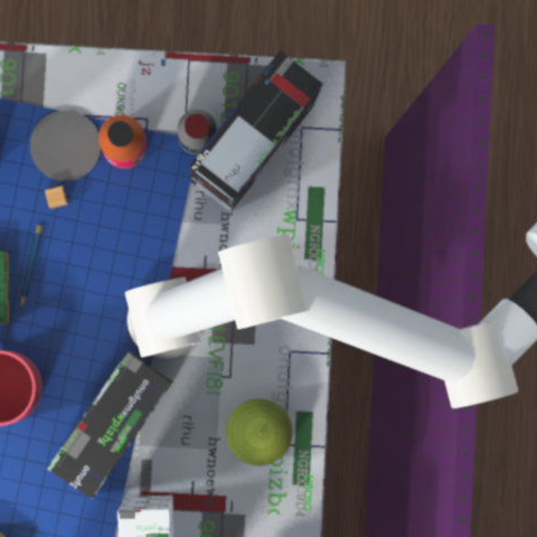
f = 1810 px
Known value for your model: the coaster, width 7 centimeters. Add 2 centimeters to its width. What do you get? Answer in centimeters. 9 centimeters
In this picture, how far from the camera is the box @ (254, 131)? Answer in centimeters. About 167 centimeters
